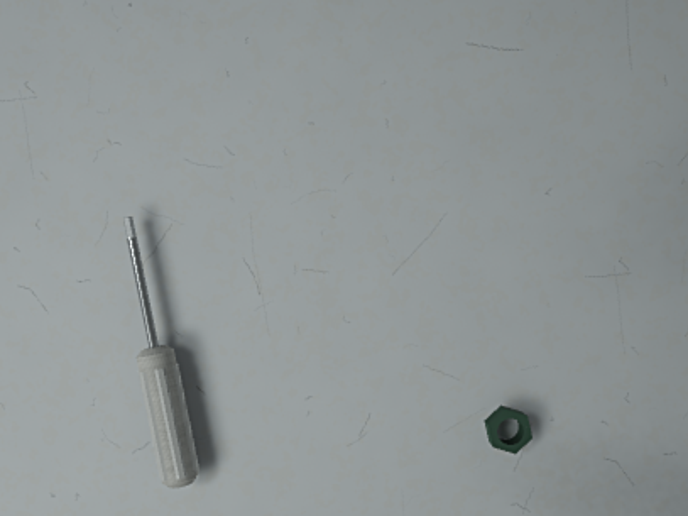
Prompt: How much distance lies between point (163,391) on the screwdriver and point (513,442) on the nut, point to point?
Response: 16.8 cm

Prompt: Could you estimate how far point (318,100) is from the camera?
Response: 32.1 cm

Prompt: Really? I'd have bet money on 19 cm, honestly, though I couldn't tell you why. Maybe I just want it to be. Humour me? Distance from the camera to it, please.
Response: 32.1 cm

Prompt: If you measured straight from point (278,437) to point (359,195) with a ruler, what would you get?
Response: 12.5 cm

